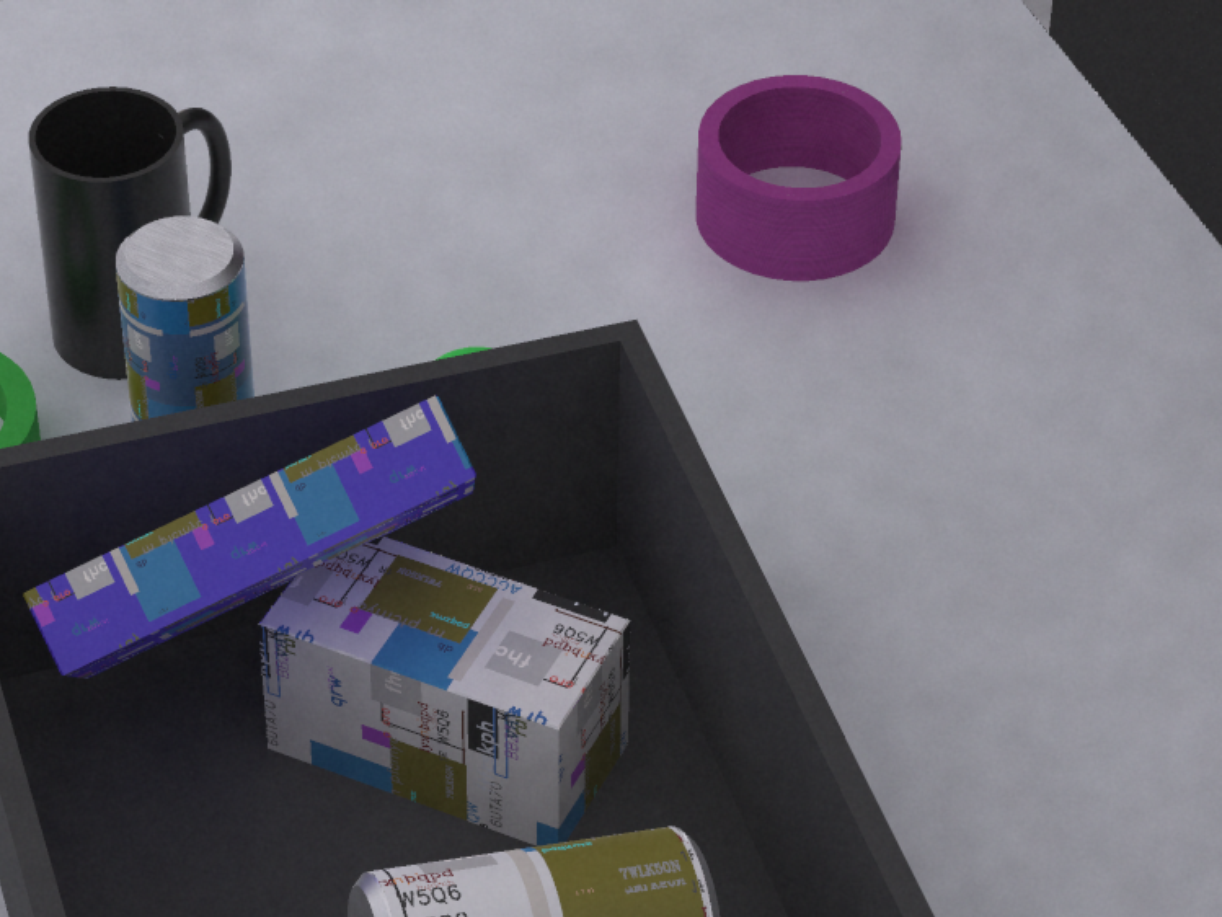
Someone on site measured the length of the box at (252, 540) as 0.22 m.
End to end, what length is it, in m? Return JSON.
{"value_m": 0.22}
